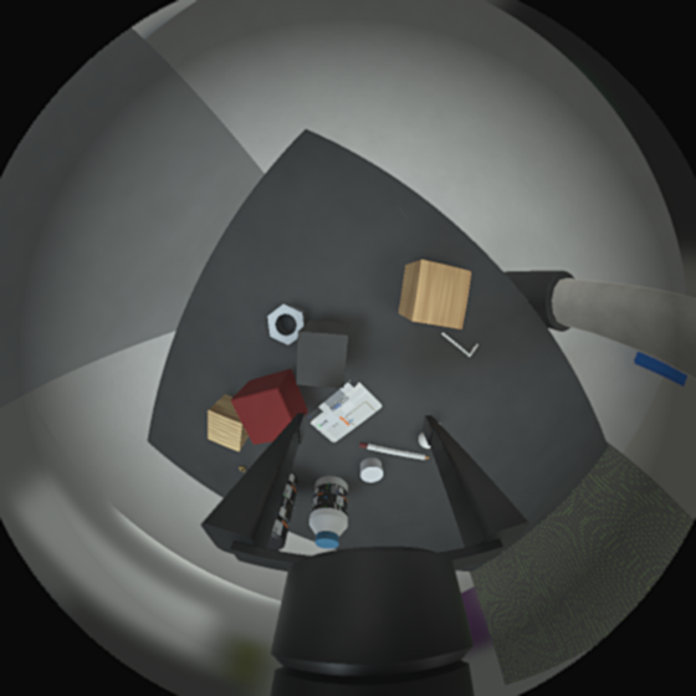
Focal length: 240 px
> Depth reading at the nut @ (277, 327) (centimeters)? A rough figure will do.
26
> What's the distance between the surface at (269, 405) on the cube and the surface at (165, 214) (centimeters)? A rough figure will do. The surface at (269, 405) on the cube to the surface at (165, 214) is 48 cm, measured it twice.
48
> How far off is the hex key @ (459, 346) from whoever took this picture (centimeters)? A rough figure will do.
28
